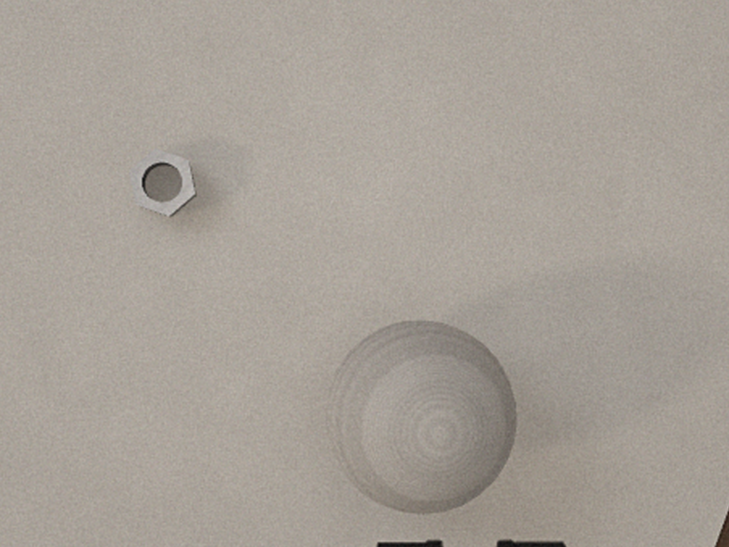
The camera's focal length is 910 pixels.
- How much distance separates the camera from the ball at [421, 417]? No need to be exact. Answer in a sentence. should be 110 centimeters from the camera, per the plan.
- The ball at [421, 417] sits 17 centimeters from the camera.
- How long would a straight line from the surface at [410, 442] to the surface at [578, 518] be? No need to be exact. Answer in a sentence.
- The 3D distance between the surface at [410, 442] and the surface at [578, 518] comes to 7 centimeters.
